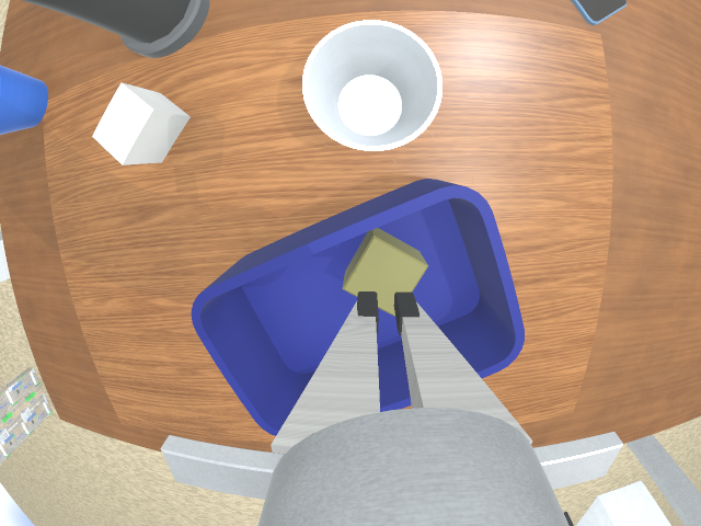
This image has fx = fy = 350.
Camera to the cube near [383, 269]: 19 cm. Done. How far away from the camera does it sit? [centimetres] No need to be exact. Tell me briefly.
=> Based on your figure, 19 cm.
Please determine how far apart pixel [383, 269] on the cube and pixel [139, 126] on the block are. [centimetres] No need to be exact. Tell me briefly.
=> I get 16 cm.
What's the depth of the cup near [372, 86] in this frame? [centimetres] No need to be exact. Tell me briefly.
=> The depth is 19 cm.
